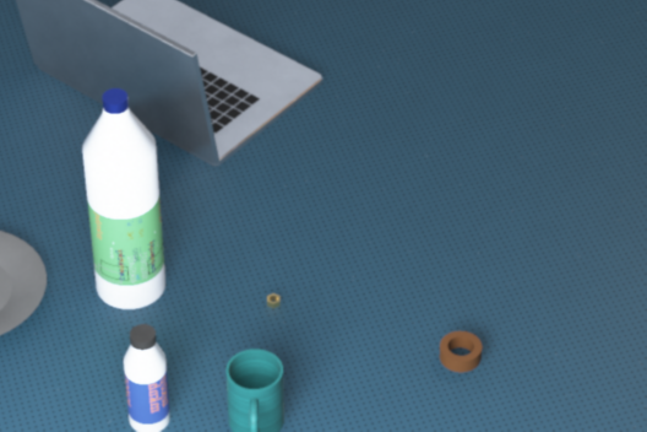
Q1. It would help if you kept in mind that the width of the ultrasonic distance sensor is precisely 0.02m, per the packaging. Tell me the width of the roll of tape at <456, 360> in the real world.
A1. 0.05m.

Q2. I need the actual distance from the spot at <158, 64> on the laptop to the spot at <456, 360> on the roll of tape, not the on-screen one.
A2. 0.56m.

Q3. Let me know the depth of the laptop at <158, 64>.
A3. 2.97m.

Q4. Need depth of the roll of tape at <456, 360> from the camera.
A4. 2.75m.

